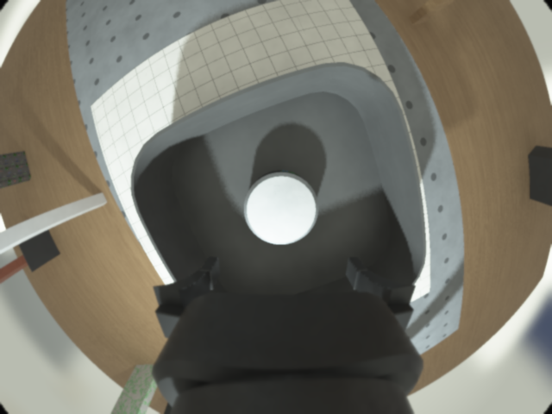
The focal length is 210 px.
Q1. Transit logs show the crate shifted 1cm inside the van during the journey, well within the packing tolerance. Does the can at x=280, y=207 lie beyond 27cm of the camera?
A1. no

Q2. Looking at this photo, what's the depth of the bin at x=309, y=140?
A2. The bin at x=309, y=140 has a depth from the camera of 25cm.

